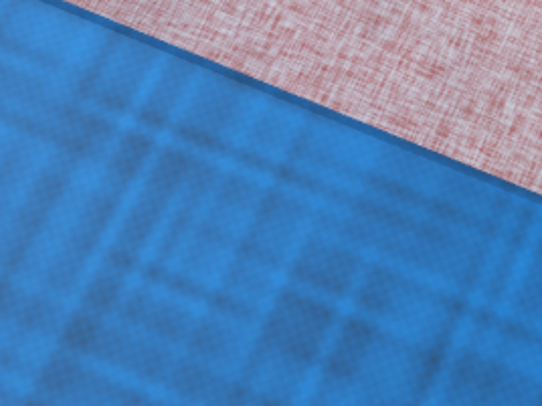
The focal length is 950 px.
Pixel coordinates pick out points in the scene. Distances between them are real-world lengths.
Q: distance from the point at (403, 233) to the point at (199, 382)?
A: roughly 30 mm
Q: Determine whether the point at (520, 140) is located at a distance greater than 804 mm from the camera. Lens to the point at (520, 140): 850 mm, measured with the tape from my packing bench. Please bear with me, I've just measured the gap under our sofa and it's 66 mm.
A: yep
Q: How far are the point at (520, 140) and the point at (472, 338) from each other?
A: roughly 761 mm
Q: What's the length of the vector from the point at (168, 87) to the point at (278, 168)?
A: roughly 19 mm
